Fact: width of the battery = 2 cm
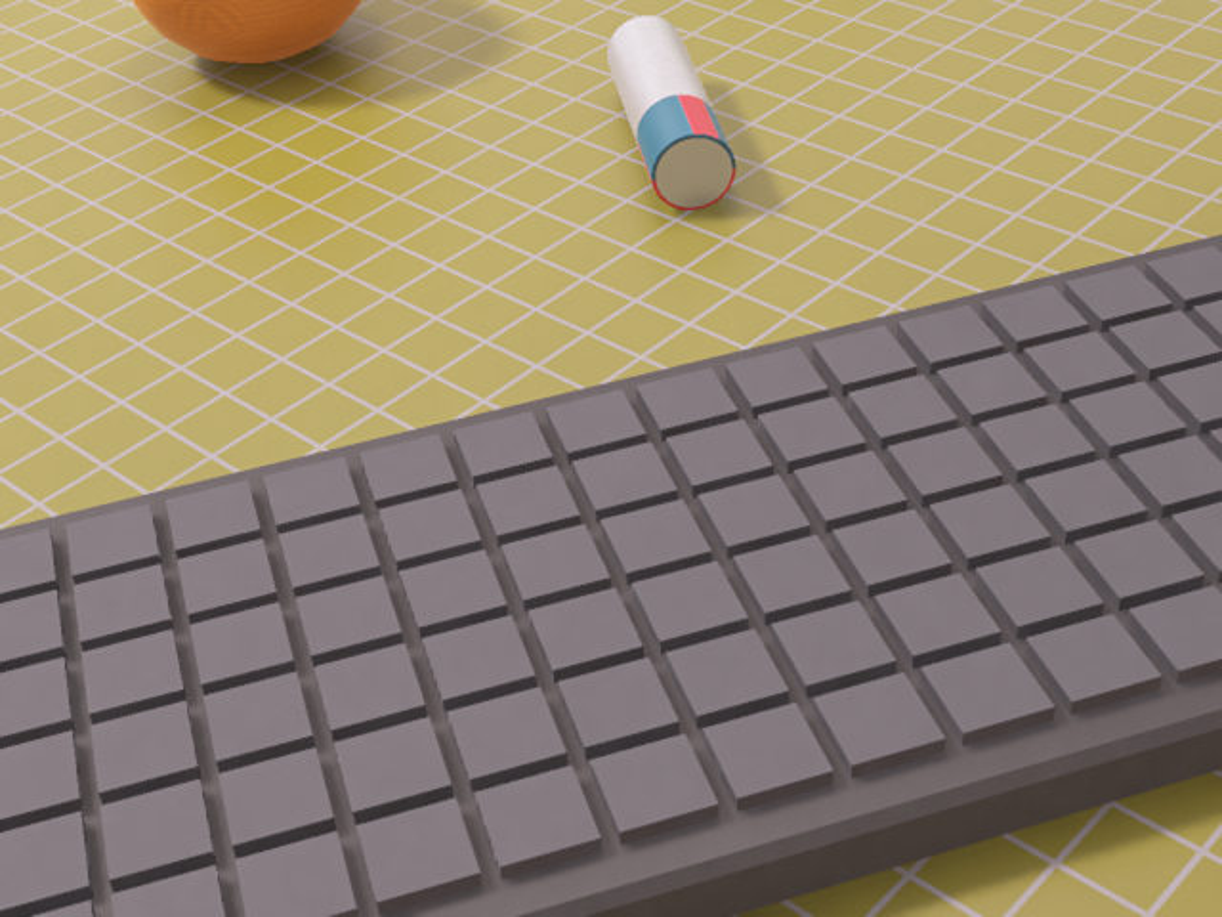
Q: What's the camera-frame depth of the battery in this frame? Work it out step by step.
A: Real size ≈ 2.0 cm, as given
Edges: (632, 128), (708, 97)
Size in the image = √((708 − 632)² + (128 − 97)²) = 82 px
Focal length ≈ 1900 px
Depth = focal length × real size / size in the image = 1900 × 2.0 / 82 = 46.3 cm
